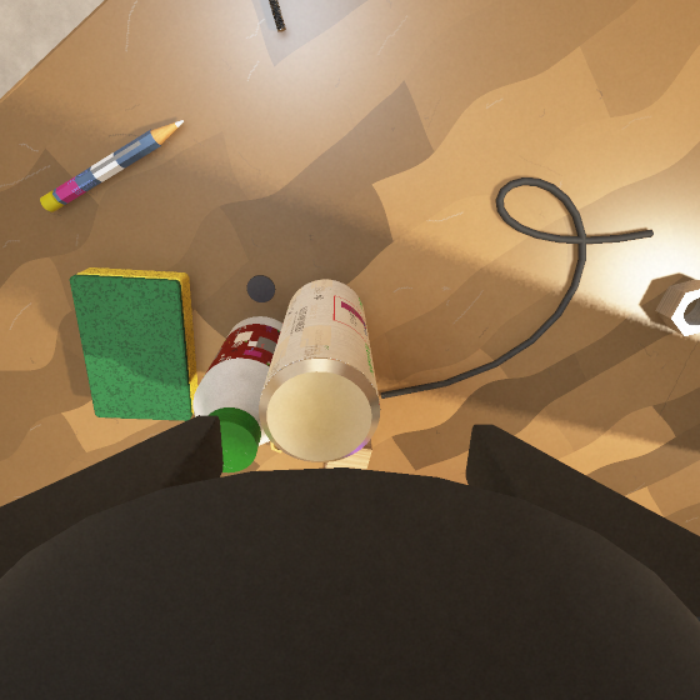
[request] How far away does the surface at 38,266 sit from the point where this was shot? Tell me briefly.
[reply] 298 mm, roughly.
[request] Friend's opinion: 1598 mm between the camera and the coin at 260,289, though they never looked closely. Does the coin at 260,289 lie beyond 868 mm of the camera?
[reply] No.
